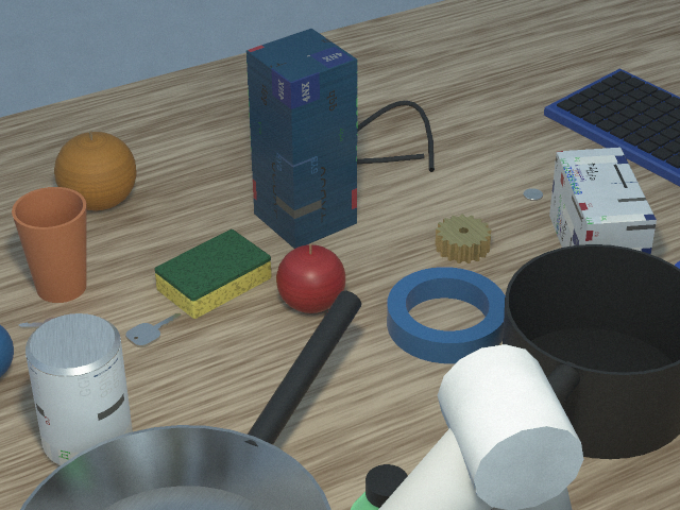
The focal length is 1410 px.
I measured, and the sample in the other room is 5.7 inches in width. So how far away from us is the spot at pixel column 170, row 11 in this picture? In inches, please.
roughly 121.6 inches
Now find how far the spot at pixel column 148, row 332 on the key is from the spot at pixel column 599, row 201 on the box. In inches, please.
roughly 17.1 inches
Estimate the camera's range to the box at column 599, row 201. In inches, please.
roughly 51.5 inches
